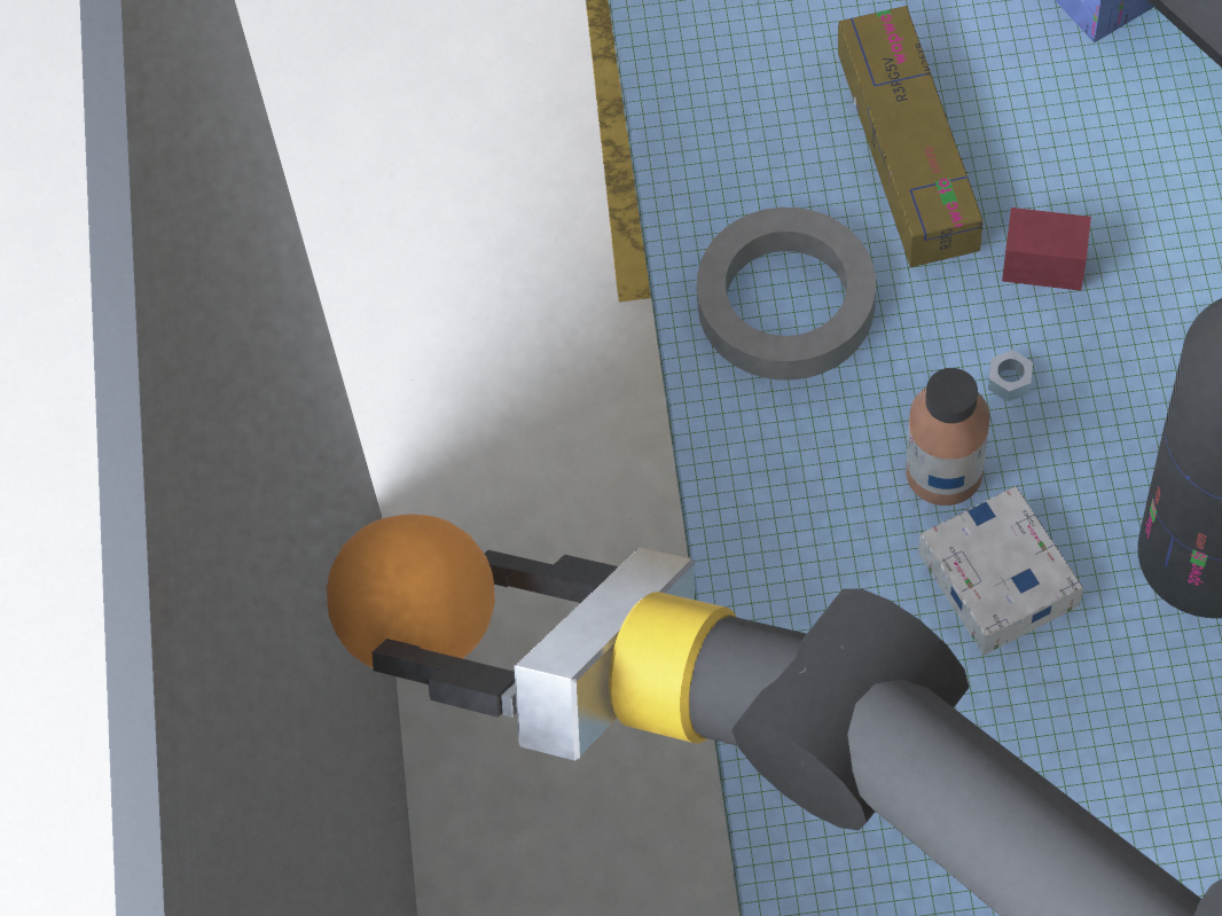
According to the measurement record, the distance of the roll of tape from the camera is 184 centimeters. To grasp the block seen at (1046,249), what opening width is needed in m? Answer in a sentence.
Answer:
The physical width of the block seen at (1046,249) comes out to 0.05 meters.
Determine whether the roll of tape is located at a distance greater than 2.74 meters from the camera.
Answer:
No.
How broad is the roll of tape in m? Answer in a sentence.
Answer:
The roll of tape has a width of 0.11 meters.
